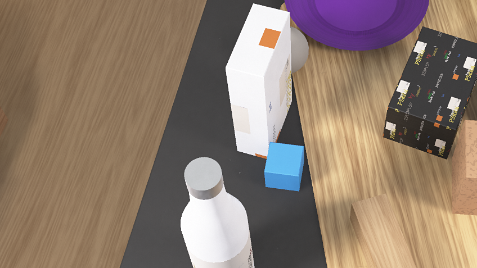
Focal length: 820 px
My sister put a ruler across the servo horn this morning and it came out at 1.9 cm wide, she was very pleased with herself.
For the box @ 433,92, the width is 7.6 cm.
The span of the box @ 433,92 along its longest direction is 13.1 cm.
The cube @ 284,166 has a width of 3.8 cm.
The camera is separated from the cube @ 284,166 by 86.9 cm.
